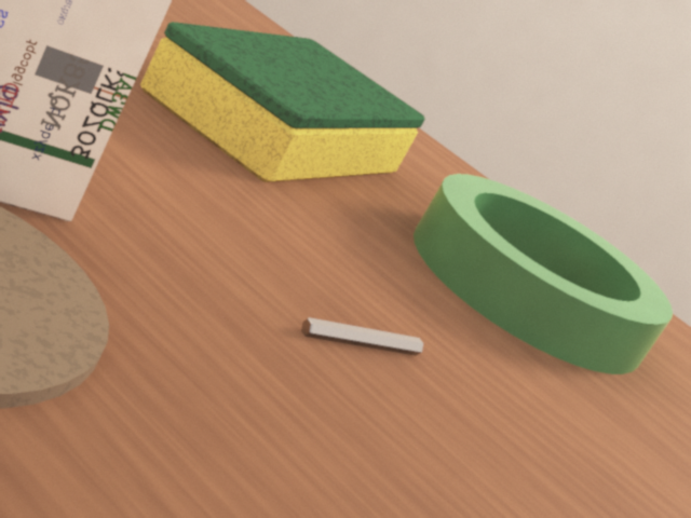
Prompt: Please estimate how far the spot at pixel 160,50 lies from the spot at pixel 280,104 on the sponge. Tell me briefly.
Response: Estimated: 59 millimeters.

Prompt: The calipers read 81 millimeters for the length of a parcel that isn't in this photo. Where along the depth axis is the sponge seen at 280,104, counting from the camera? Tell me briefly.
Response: 441 millimeters, roughly.

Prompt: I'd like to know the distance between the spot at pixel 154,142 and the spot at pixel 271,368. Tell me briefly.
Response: About 136 millimeters.

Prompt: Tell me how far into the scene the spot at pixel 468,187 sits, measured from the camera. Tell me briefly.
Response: Estimated at 488 millimeters.

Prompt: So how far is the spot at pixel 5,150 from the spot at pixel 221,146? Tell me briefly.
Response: approx 138 millimeters

